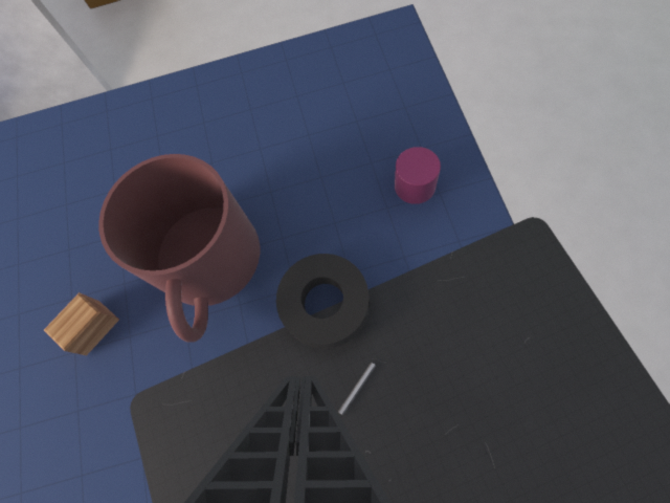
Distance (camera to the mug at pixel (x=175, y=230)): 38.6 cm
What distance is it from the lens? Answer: 38.6 cm
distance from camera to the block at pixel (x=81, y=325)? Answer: about 33.7 cm
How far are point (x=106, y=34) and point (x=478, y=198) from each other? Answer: about 173.9 cm
